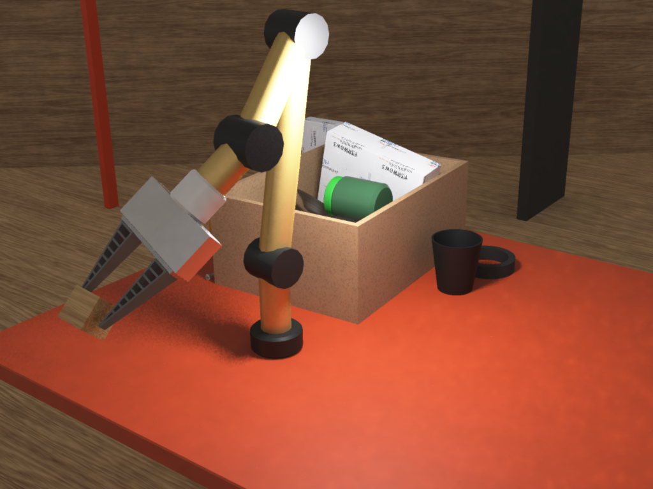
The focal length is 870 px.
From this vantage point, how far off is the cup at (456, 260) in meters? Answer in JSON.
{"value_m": 1.455}
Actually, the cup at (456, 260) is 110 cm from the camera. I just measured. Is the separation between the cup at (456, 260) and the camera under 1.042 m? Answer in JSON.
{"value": false}
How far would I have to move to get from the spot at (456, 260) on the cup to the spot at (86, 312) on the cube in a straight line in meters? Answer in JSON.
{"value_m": 0.49}
